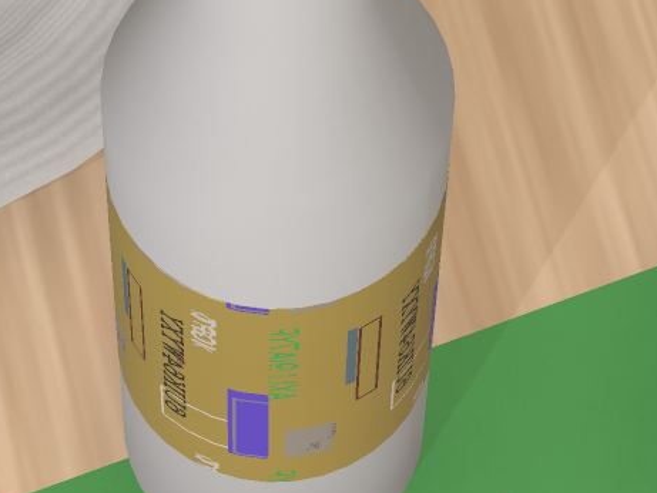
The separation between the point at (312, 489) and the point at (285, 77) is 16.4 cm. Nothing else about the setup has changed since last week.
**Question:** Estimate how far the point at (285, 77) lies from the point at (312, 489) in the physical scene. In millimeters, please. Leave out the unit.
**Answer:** 164

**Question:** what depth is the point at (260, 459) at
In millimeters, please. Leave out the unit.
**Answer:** 848

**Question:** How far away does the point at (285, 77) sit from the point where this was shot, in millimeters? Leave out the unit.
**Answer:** 726

